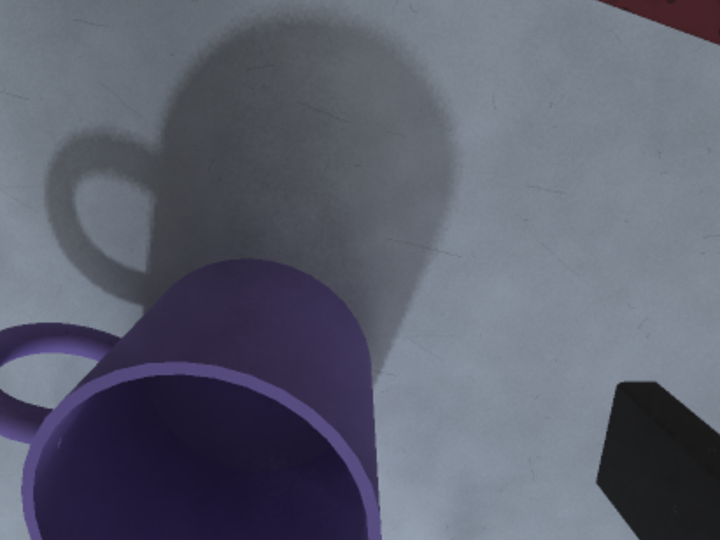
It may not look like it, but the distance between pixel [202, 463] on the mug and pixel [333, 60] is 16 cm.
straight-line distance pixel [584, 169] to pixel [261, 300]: 11.4 cm.
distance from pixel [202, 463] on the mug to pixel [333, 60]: 16 cm.
